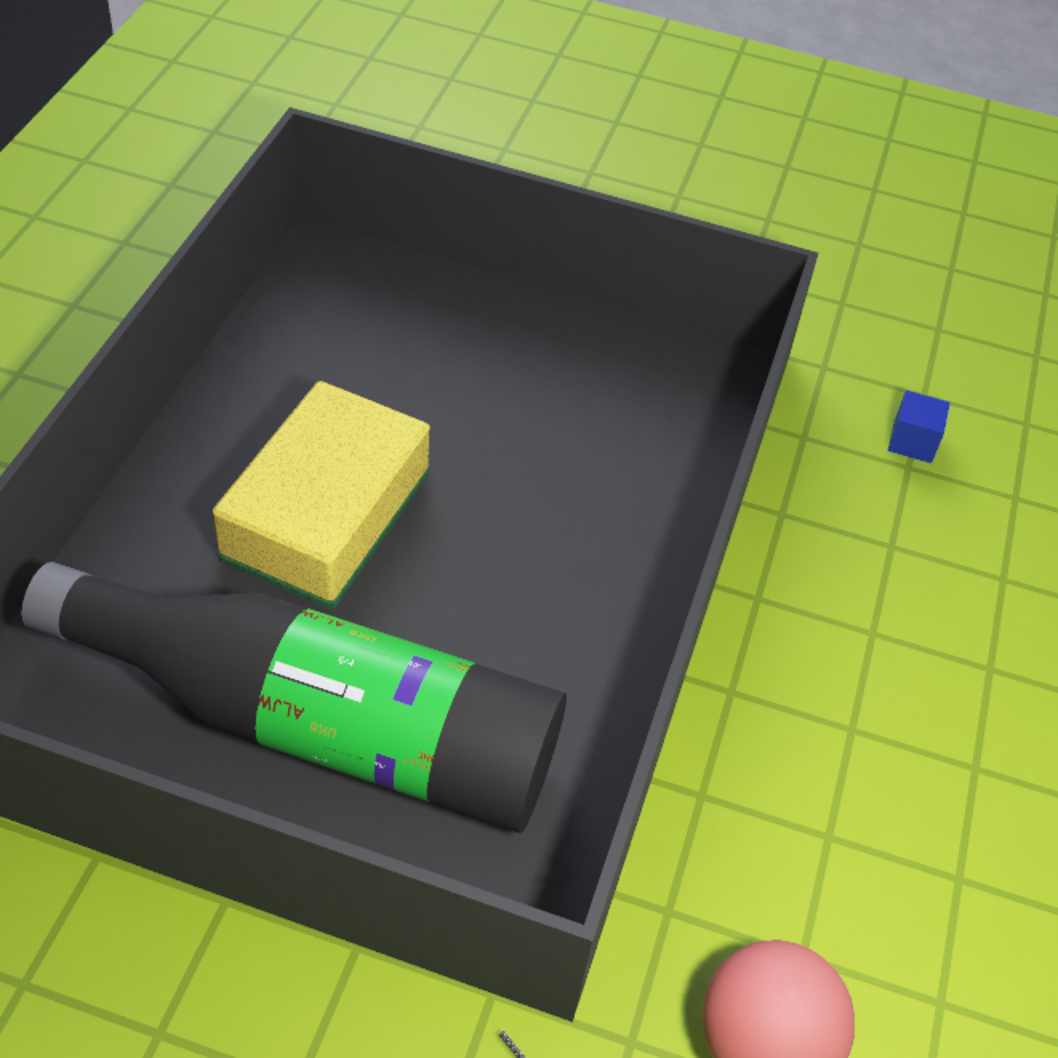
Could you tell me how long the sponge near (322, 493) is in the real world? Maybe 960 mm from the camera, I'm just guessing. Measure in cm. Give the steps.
Distance: about 71.4 cm
Opposite edges: (259, 579), (381, 406)
Apparent span = sqrt((381 - 259)^2 + (579 - 406)^2) = 212 px
Focal length: about 1500 px
True span = distance * apparent span / focal length = 71.4 * 212 / 1500 = 10.1 cm
